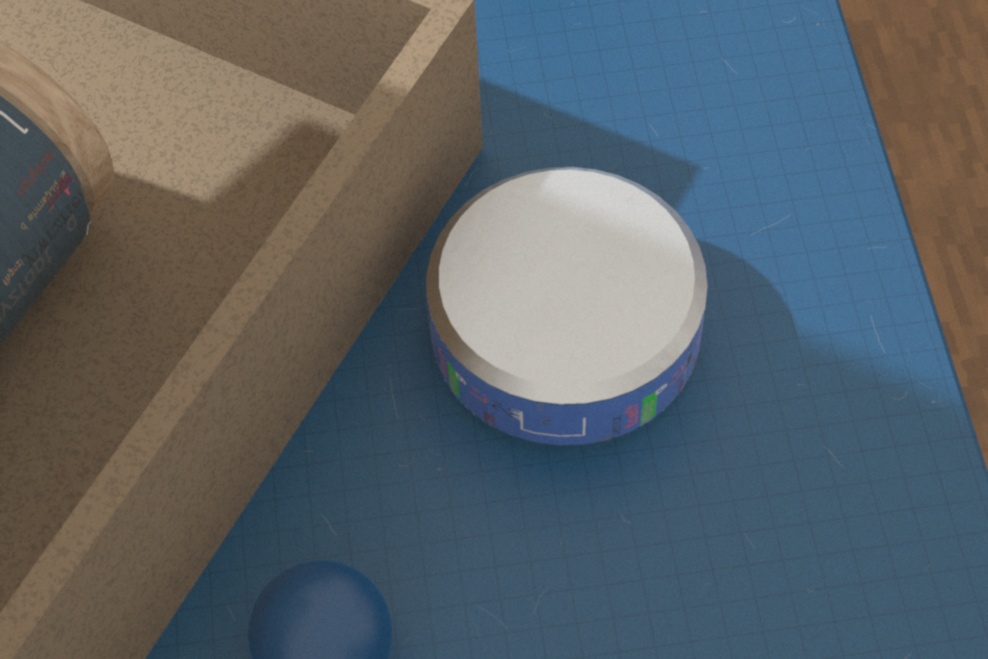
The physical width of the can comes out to 8.3 cm.
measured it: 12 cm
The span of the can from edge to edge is 12 cm.
